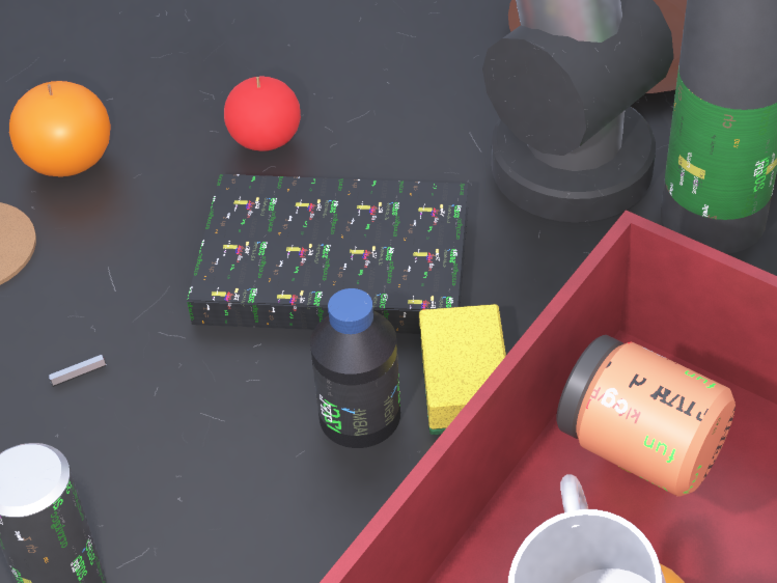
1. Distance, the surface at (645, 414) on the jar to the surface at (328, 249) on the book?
340 millimetres
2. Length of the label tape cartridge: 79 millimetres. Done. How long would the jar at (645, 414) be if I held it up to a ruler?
108 millimetres
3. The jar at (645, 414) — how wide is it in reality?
75 millimetres
